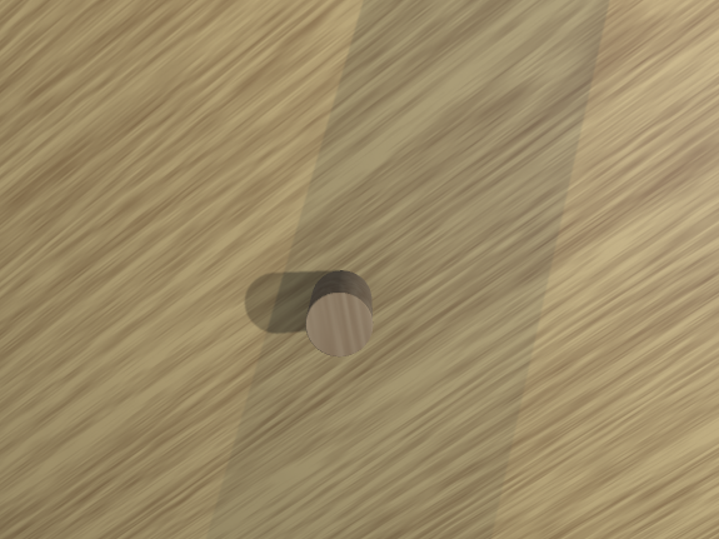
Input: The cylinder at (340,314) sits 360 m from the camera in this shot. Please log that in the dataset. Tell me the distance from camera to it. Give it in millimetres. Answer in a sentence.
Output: Roughly 360 mm. The 360 m figure must have the wrong number or unit.
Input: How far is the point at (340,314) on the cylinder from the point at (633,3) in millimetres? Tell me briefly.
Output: I'd say 215 mm.
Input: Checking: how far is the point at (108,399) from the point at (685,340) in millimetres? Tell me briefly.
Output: Approximately 332 mm.
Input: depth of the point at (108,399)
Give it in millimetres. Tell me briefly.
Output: About 421 mm.
